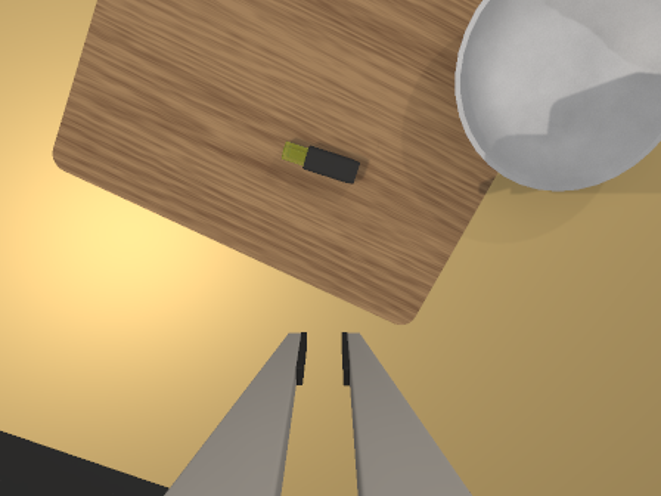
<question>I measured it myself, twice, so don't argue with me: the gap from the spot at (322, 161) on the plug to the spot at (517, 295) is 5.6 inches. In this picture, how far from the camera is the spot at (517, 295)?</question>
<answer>10.5 inches.</answer>
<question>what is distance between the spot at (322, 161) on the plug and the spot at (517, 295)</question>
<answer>5.6 inches.</answer>
